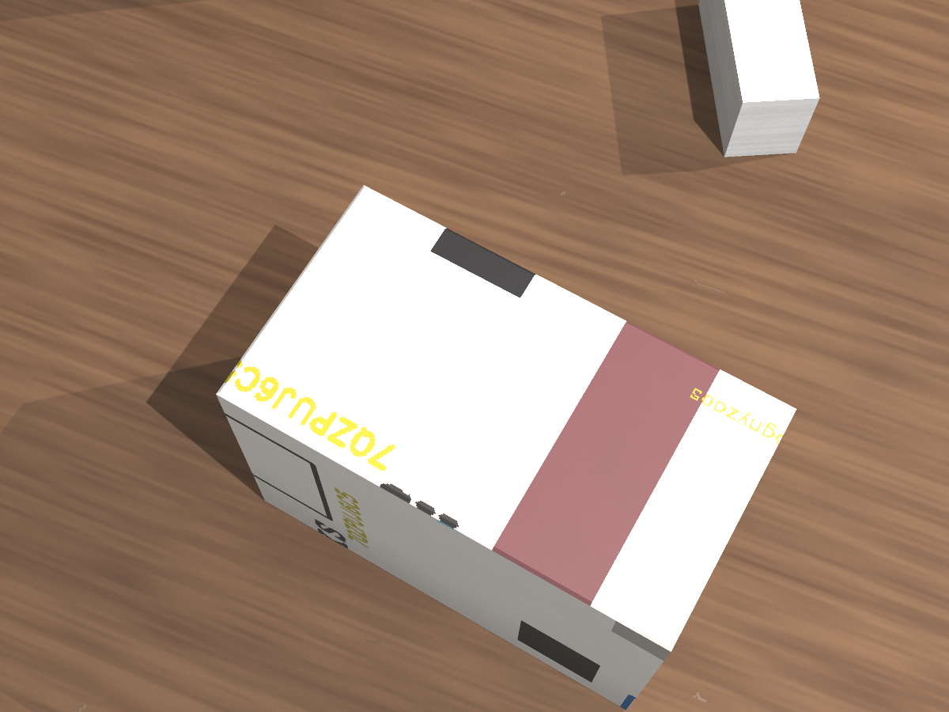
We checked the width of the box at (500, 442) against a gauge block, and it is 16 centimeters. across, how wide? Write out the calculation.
Real span = 16.0 cm, as given
No estimate is needed, so the answer is 16.0 cm.
